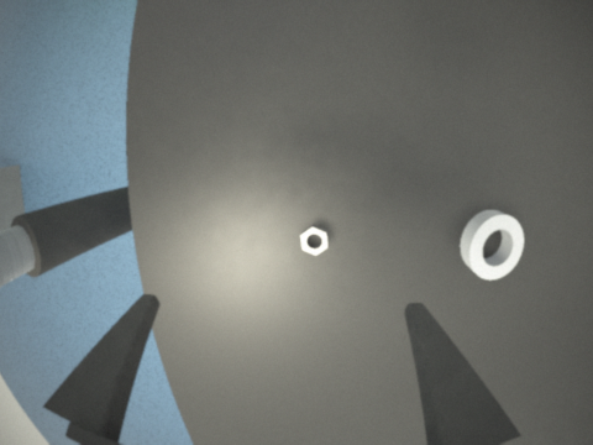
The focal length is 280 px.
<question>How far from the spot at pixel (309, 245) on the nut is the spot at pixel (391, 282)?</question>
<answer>7.7 cm</answer>
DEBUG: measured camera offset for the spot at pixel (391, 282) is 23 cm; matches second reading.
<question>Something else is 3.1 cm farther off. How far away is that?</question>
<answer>26.1 cm</answer>
